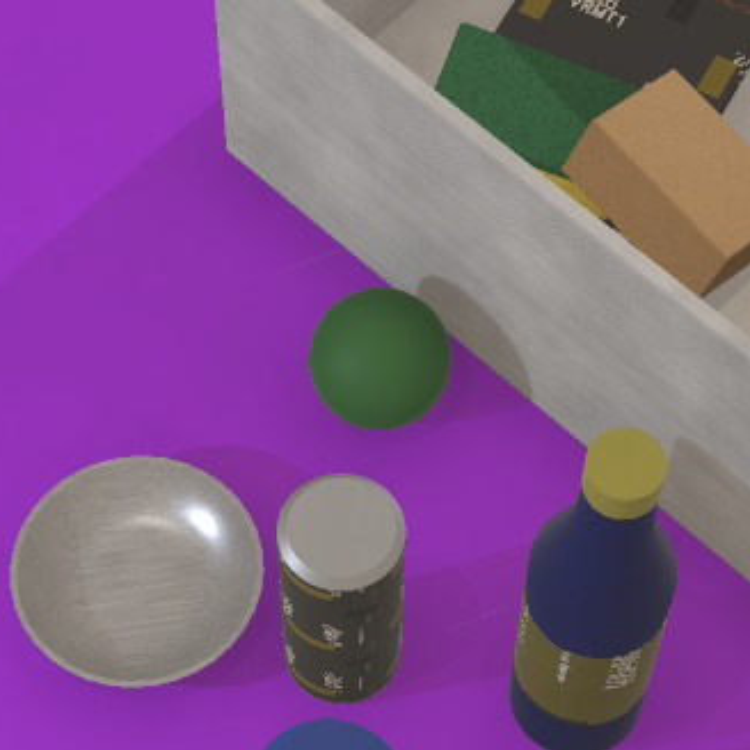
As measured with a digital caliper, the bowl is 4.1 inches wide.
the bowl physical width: 4.1 inches
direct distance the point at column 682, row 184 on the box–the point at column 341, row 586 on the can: 10 inches
